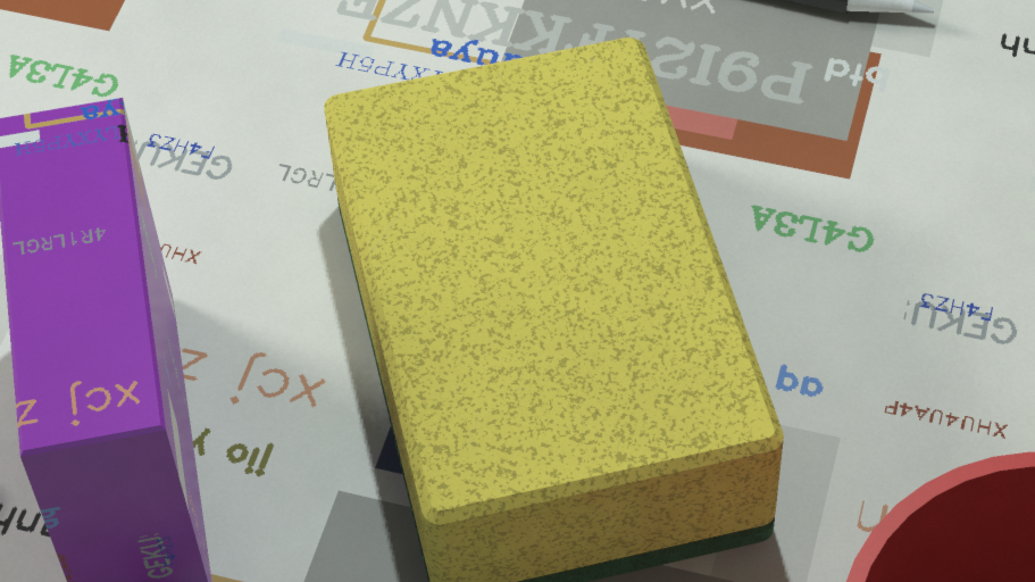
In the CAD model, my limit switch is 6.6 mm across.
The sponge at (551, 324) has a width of 76 mm.
